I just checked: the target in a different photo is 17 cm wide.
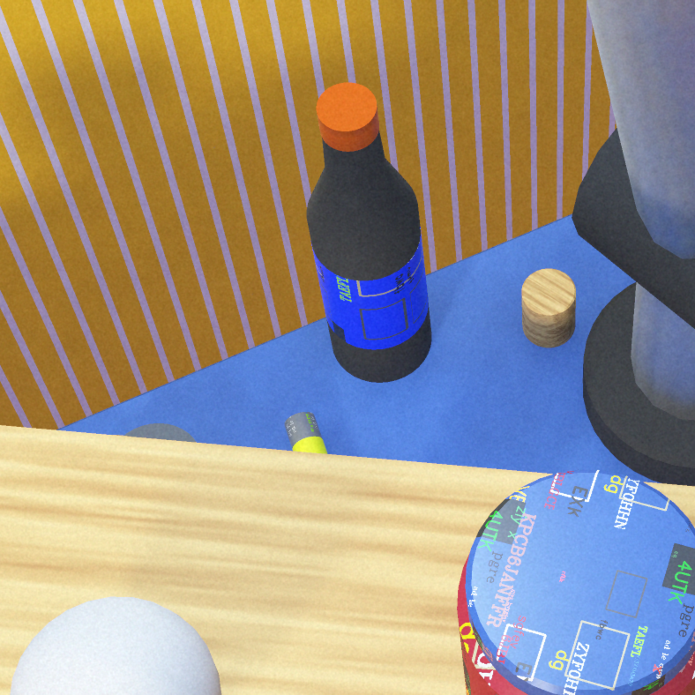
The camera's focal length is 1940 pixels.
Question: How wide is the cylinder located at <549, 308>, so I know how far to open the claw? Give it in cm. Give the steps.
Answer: Depth ≈ 112.3 cm
Edges: (522, 307), (575, 307)
Apparent span = 575 − 522 = 53 px
True span = depth × apparent span ÷ focal length = 112.3 × 53 ÷ 1940 = 3.1 cm
